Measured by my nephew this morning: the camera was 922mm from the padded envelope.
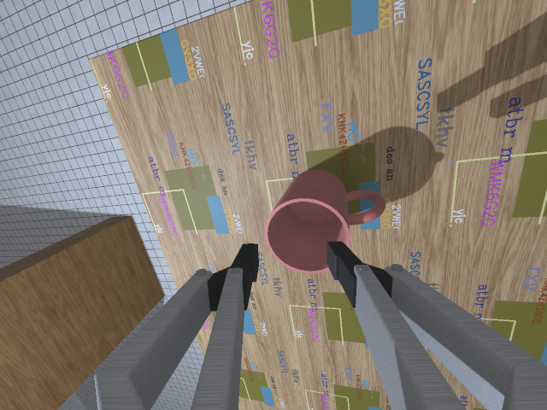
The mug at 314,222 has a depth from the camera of 314mm.
